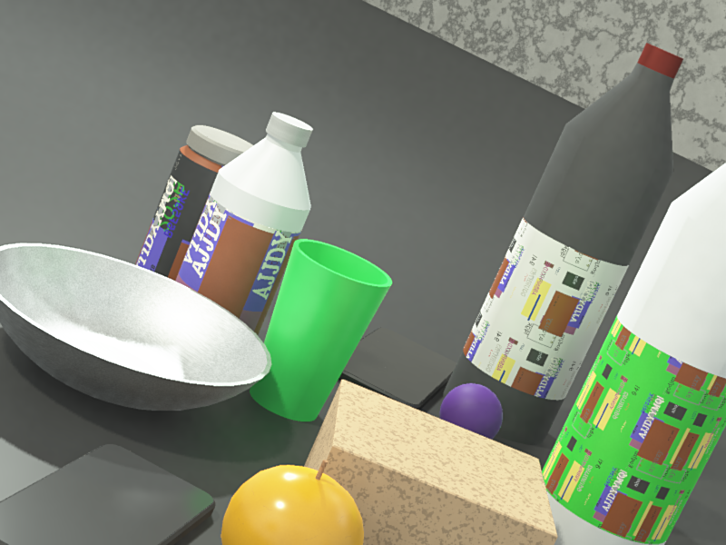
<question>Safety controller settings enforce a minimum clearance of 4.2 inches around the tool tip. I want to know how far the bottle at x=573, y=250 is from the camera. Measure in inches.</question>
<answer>40.4 inches</answer>
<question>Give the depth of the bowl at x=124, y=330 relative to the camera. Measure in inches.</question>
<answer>36.3 inches</answer>
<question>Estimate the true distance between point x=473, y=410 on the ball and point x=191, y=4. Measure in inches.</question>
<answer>79.9 inches</answer>
